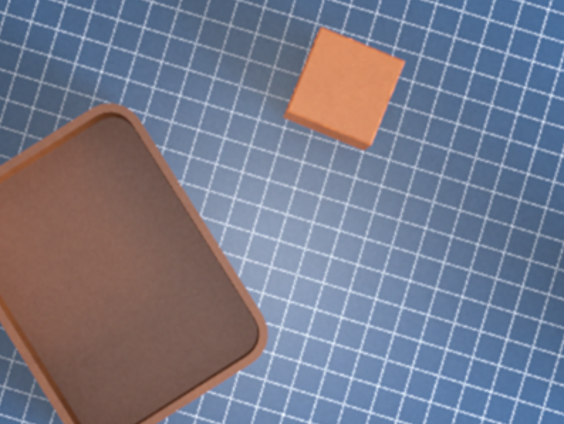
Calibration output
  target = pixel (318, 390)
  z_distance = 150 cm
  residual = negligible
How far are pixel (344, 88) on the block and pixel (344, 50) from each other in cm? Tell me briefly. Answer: Straight line: 2.7 cm.
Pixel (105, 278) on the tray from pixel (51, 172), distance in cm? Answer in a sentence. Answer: It comes to 8.5 cm.
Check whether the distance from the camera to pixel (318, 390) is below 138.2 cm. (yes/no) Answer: No.
